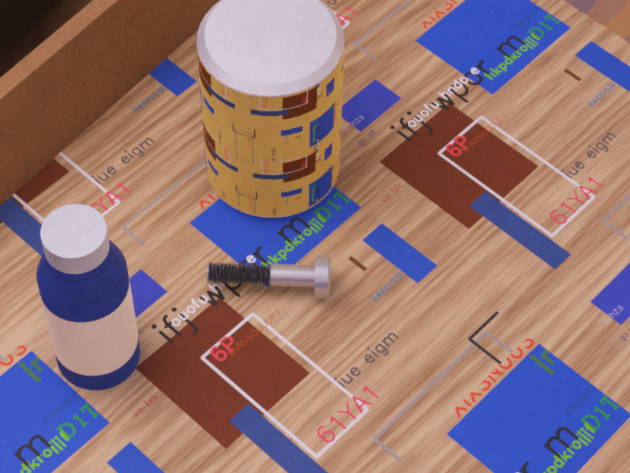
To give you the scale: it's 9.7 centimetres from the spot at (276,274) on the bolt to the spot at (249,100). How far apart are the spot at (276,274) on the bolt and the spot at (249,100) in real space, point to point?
9.7 centimetres.
